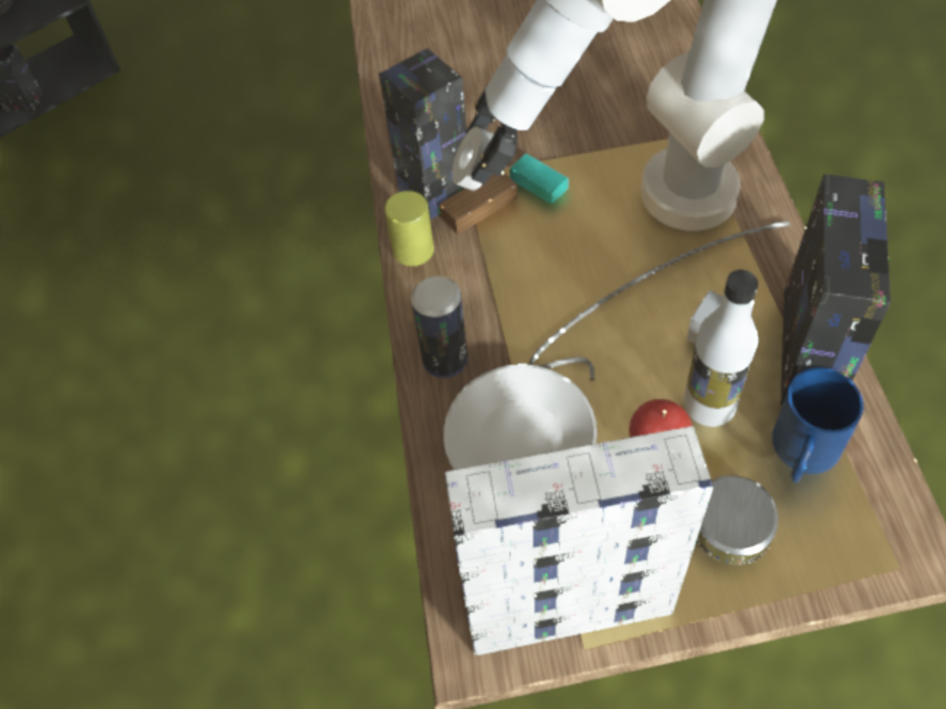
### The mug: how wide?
Looks like 7.1 cm.

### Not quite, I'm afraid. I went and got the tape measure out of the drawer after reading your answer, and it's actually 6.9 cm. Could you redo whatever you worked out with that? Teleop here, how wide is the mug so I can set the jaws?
It's 6.9 cm.

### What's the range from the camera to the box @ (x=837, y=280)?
91.3 cm from the camera.

